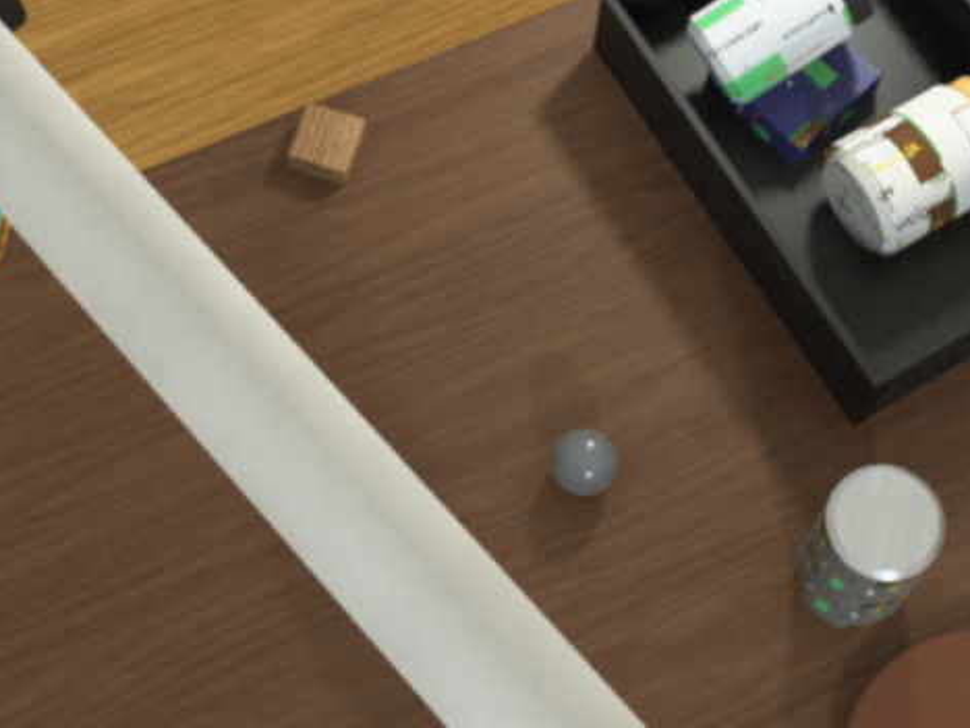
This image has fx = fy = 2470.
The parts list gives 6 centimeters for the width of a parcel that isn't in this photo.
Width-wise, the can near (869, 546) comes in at 6 centimeters.
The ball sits 146 centimeters from the camera.
